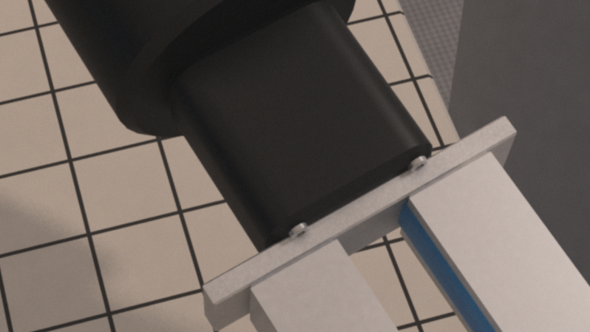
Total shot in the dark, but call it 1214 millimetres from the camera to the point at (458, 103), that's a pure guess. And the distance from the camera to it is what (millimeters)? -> 1402 millimetres
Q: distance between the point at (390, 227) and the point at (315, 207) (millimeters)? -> 29 millimetres
